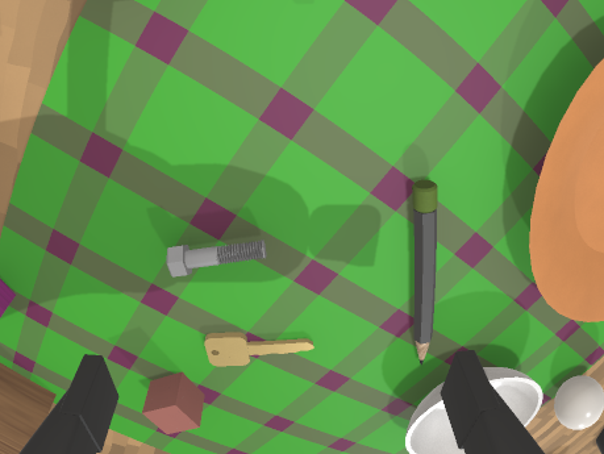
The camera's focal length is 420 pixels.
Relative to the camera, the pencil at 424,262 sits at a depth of 6.9in.
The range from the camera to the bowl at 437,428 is 9.7in.
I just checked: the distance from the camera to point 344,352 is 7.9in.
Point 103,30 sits 4.7in from the camera.
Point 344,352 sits 7.9in from the camera.
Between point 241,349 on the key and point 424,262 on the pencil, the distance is 3.7in.
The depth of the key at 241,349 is 7.5in.
